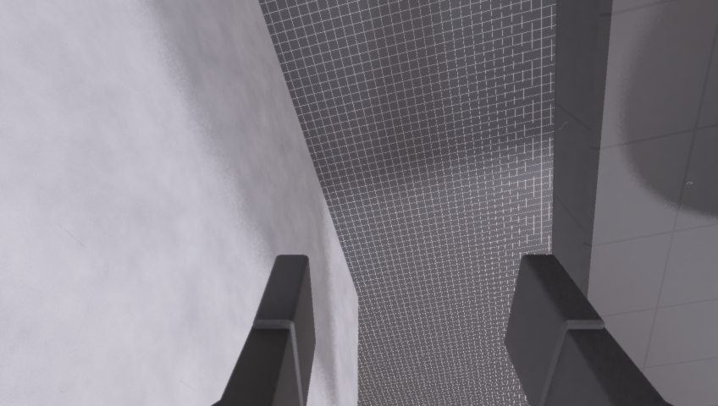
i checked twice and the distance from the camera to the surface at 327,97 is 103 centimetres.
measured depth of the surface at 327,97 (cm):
103
